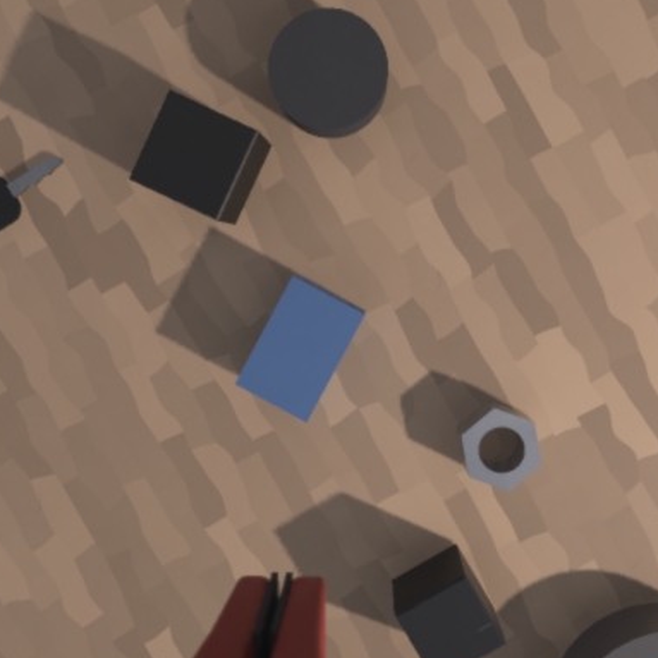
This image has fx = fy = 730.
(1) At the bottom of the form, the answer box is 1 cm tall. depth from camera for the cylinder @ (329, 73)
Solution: The camera is 29.7 cm from the cylinder @ (329, 73).
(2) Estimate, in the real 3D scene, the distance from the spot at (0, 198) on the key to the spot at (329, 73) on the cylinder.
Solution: roughly 15.9 cm
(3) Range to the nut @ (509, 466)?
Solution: Depth: 32.3 cm.
